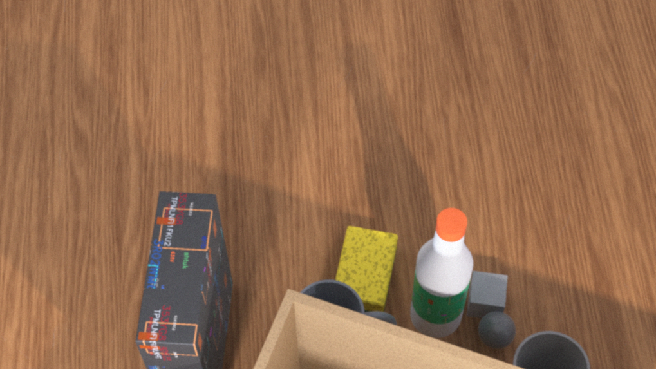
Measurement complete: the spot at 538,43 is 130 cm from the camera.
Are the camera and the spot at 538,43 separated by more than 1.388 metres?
Nope
